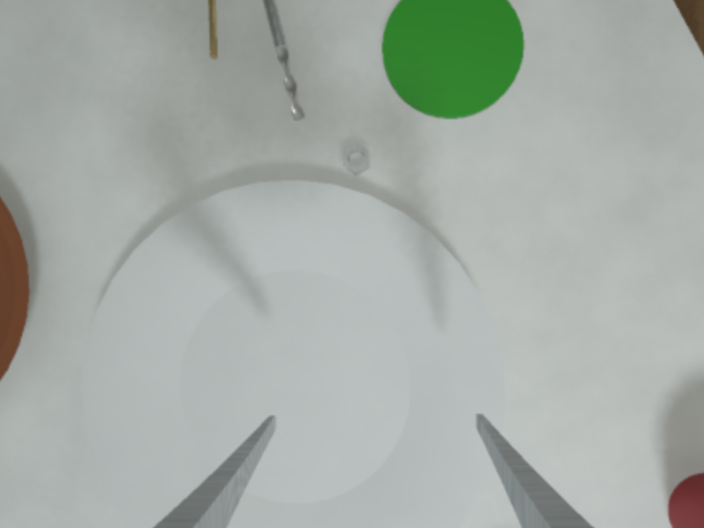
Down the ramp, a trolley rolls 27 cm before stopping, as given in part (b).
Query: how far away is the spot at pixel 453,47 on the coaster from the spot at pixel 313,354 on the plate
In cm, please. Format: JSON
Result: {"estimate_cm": 21.2}
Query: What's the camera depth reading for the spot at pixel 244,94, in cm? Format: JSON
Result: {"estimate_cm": 24.5}
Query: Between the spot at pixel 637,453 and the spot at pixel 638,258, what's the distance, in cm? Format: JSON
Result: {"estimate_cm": 12.1}
